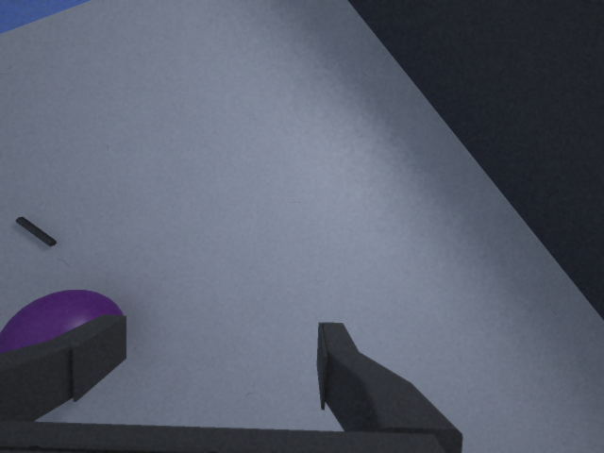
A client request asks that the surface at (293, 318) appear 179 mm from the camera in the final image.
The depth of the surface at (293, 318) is 257 mm.
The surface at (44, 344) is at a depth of 91 mm.
